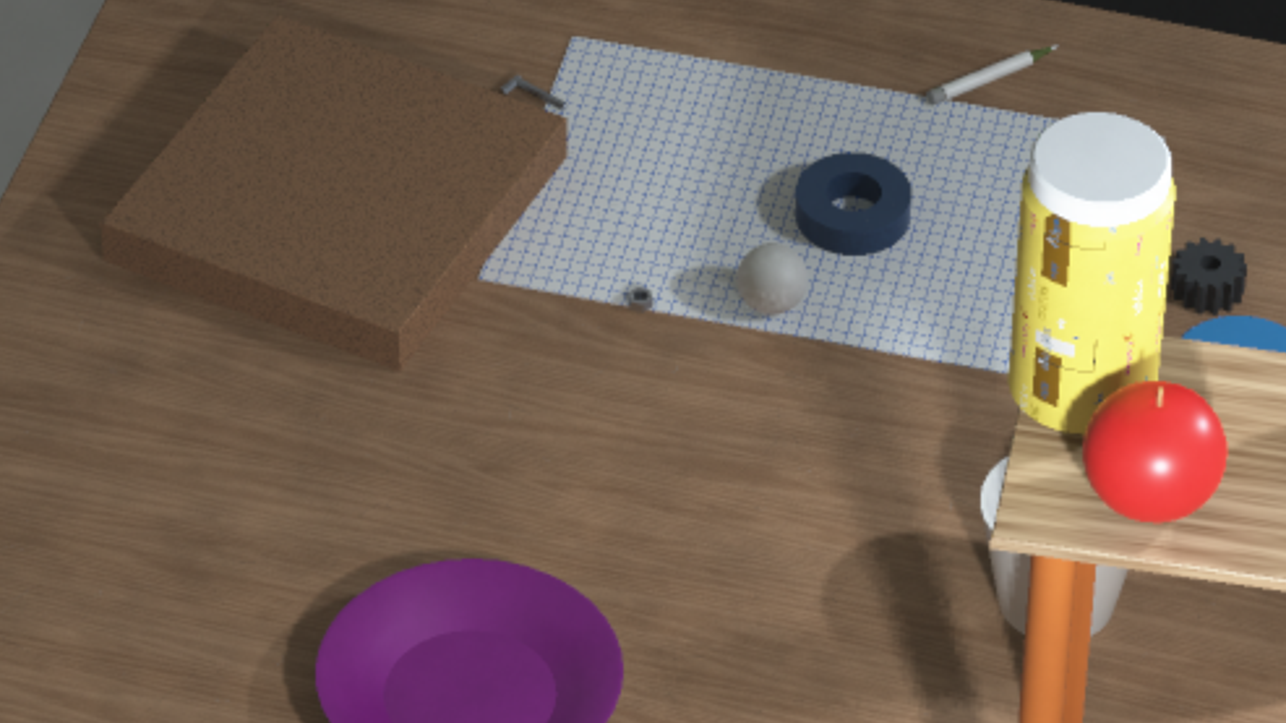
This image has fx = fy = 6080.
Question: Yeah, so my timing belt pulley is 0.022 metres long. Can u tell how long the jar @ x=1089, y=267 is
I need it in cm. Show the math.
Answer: Distance from the camera ≈ 287.0 cm
Endpoints: (1080, 433), (1103, 112)
Size in the image = sqrt((1103 - 1080)^2 + (433 - 112)^2) = 322 px
Real size = distance from the camera * size in the image / focal length = 287.0 * 322 / 6080 = 15.2 cm
